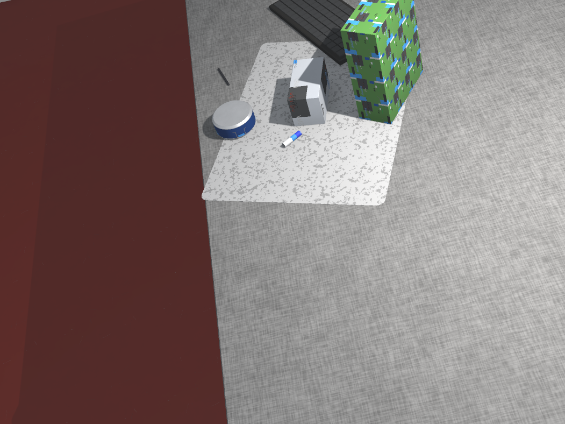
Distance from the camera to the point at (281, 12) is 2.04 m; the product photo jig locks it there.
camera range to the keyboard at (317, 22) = 1.97 m
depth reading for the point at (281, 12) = 2.04 m
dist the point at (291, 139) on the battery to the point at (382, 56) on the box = 0.28 m
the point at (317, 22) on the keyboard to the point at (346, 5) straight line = 0.09 m
